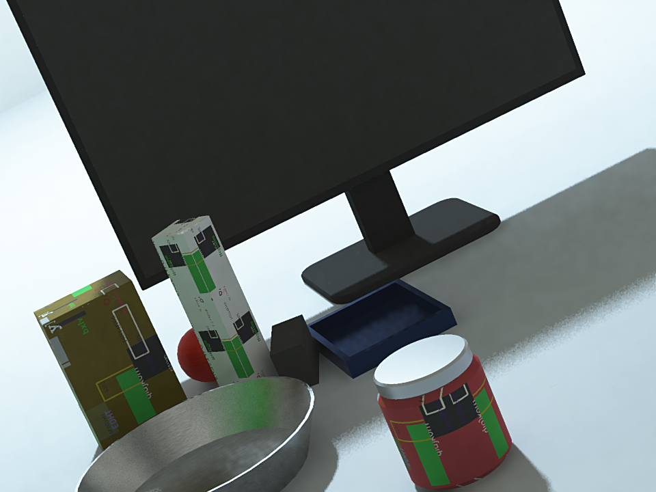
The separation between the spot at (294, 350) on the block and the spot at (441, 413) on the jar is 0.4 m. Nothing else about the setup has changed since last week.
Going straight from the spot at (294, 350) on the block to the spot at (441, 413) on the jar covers 0.4 m.
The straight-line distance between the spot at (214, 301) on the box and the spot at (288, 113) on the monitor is 0.35 m.
